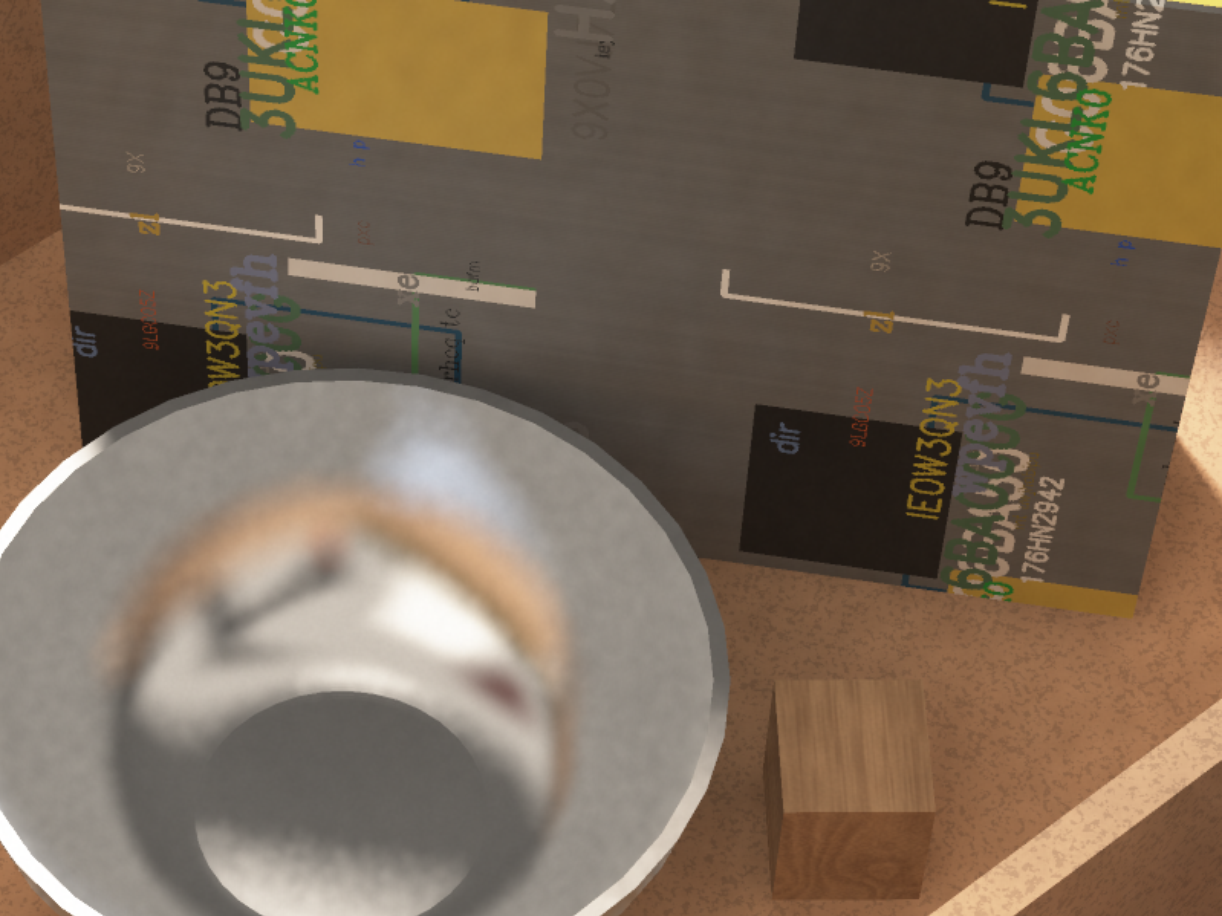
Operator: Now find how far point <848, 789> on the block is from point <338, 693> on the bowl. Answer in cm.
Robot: approx. 10 centimetres
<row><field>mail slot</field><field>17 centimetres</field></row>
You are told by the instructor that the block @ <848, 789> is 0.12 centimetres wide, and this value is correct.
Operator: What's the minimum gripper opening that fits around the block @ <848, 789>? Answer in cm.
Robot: I think there's been a mix-up: it looks like 3 centimetres, not 0.12 centimetres.
